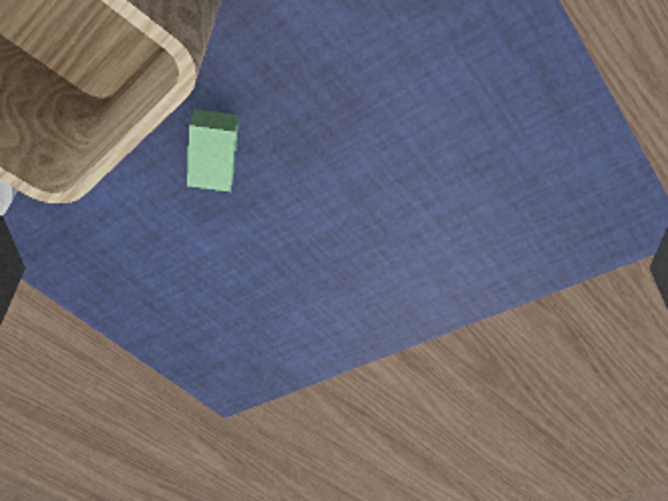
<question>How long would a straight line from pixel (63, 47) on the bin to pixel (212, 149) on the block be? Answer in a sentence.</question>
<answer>The Euclidean distance from pixel (63, 47) on the bin to pixel (212, 149) on the block measures 102 millimeters.</answer>
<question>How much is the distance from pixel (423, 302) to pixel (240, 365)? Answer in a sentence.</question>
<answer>The Euclidean distance from pixel (423, 302) to pixel (240, 365) measures 171 millimeters.</answer>
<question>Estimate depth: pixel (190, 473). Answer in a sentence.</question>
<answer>The depth of pixel (190, 473) is 753 millimeters.</answer>
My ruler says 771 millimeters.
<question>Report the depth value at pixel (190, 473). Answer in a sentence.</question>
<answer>The range from the camera to pixel (190, 473) is 771 millimeters.</answer>
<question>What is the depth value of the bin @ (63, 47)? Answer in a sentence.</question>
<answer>The camera is separated from the bin @ (63, 47) by 390 millimeters.</answer>
